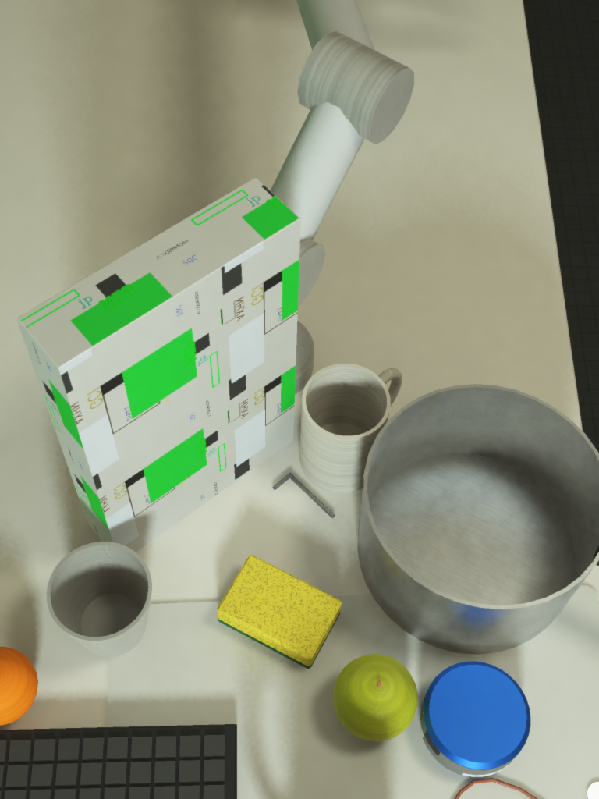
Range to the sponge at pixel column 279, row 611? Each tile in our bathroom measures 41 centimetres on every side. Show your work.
Real span ≈ 9.1 cm
Endpoints: (231, 585), (327, 636)
Apparent span = √((327 − 231)² + (636 − 585)²) = 109 px
Focal length ≈ 1070 px
Depth = focal length × real span ÷ apparent span = 1070 × 9.1 ÷ 109 = 89.3 cm
